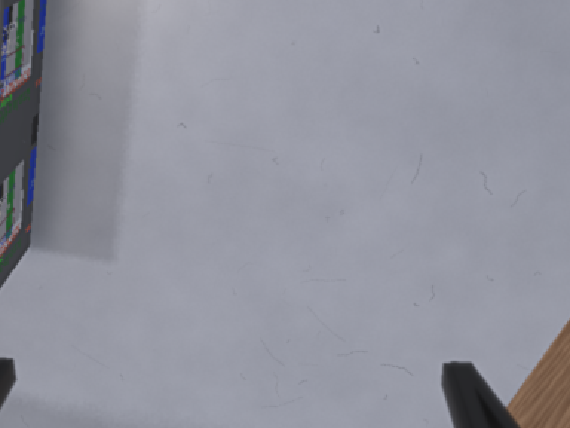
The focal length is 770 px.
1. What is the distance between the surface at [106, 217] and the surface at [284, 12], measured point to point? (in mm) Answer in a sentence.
I get 124 mm.
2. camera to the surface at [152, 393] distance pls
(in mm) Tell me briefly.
Looks like 391 mm.
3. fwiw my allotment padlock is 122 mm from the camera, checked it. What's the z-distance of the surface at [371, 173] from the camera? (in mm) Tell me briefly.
Approximately 339 mm.
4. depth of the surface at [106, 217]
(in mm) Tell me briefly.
350 mm, roughly.
